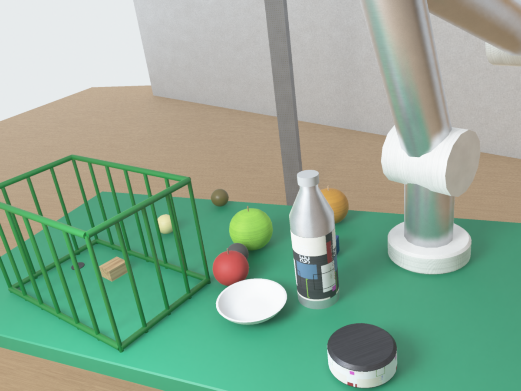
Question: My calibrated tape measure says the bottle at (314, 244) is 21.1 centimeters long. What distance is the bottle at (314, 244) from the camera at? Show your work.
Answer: Physical span = 21.1 cm (your figure)
Opposite edges: (306, 170), (321, 308)
Span in the image = √((321 - 306)² + (308 - 170)²) = 139 px
Focal length ≈ 500 px
Distance from the camera = focal length · physical span / span in the image = 500 · 21.1 / 139 = 75.9 cm
